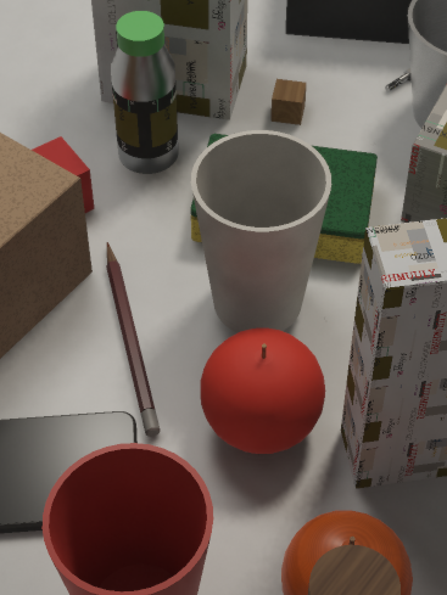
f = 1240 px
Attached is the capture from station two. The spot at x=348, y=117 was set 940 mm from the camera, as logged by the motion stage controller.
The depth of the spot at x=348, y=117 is 940 mm.
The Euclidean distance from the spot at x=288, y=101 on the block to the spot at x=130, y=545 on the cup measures 374 mm.
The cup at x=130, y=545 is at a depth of 695 mm.
